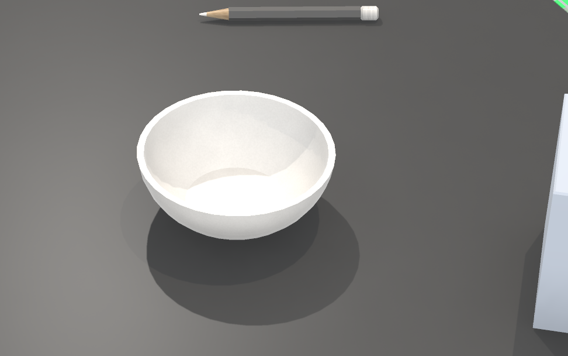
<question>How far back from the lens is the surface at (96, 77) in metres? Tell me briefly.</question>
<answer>Depth: 0.928 m.</answer>
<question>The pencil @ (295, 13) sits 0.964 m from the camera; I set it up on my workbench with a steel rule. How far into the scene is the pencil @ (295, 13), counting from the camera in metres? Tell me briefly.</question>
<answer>Using the given value, 0.964 m.</answer>
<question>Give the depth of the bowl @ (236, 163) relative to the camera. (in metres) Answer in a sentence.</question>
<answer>The camera is 0.872 m from the bowl @ (236, 163).</answer>
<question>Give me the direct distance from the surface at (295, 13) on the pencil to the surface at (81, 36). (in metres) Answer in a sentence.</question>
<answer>It comes to 0.108 m.</answer>
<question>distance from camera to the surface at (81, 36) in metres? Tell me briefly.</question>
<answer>0.953 m.</answer>
